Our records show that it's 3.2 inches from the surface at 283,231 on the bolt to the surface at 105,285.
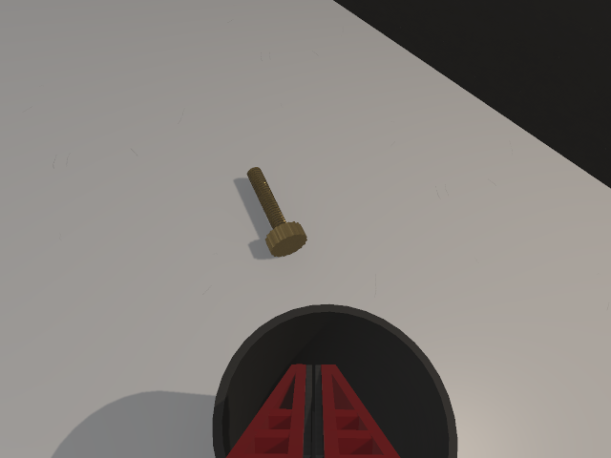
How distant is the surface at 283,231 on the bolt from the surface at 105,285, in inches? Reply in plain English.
3.2 inches
